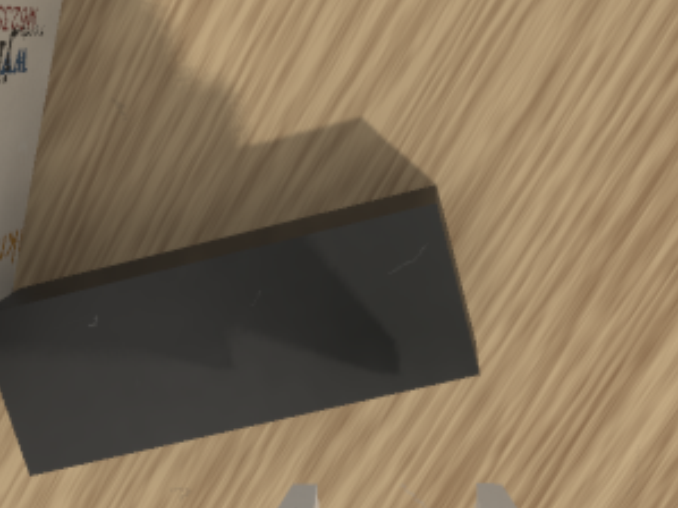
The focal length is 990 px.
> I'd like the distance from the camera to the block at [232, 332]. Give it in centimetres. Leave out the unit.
17.6
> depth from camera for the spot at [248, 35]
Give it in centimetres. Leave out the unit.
18.4
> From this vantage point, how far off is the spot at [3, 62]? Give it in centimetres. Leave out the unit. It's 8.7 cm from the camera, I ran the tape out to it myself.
8.7
